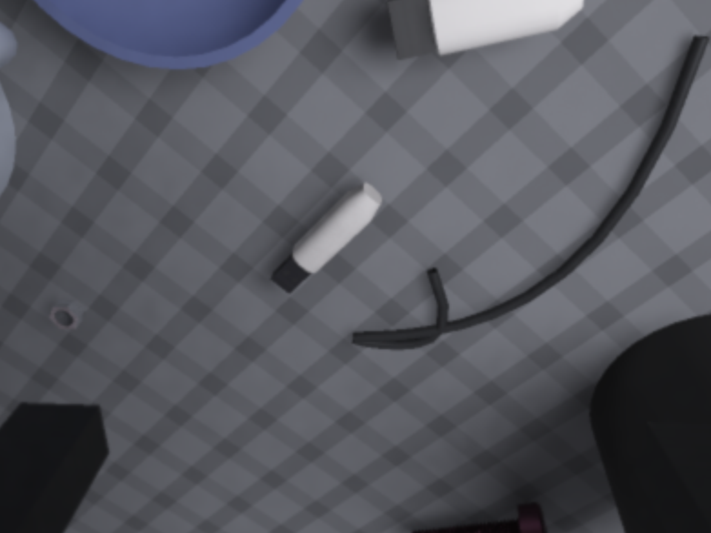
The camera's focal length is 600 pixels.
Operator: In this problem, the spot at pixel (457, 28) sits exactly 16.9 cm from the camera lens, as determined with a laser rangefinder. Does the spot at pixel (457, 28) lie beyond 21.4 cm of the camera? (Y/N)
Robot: N
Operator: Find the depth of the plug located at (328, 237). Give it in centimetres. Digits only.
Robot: 21.7
